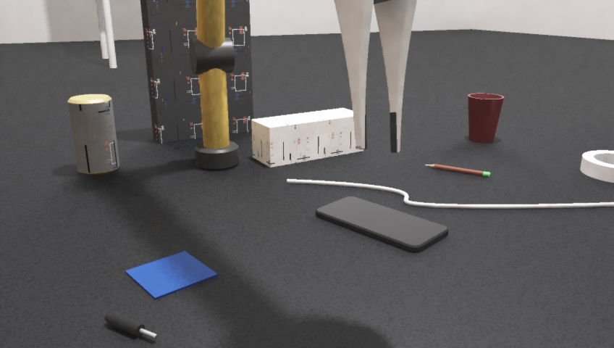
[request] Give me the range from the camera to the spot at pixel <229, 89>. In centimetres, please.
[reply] approximately 108.3 cm
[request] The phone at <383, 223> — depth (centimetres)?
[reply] approximately 65.5 cm
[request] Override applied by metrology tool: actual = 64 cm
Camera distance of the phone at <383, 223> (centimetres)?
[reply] 64 cm
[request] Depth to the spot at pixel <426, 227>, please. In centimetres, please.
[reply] approximately 63 cm
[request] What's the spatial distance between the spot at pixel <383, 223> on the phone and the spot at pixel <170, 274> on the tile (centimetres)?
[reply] approximately 25.7 cm
